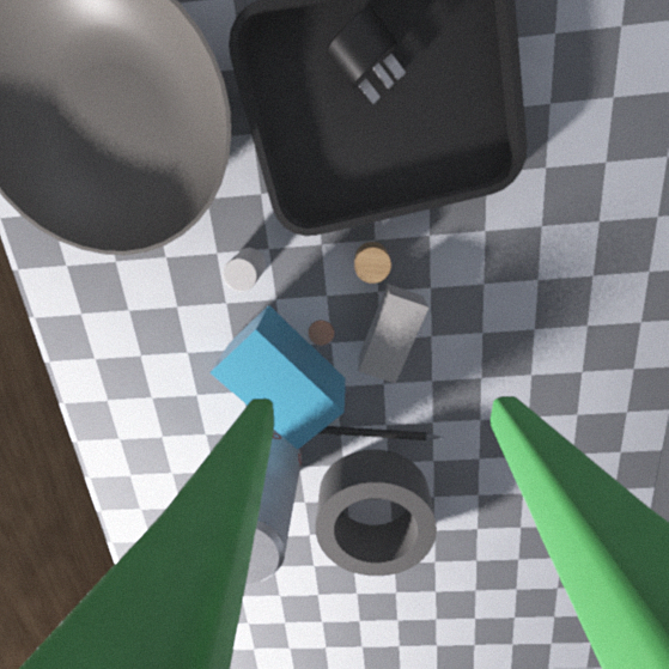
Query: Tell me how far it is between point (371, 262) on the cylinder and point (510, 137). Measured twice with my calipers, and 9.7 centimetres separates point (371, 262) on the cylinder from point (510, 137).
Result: 9.7 centimetres.
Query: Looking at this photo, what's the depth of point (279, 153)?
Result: Approx. 25.9 centimetres.
